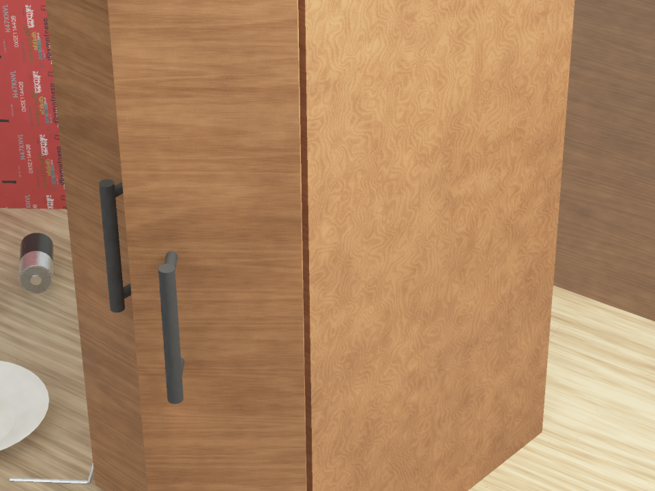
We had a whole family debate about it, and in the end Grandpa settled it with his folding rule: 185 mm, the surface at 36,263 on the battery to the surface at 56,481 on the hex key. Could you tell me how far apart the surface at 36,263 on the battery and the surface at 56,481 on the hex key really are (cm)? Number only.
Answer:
18.5
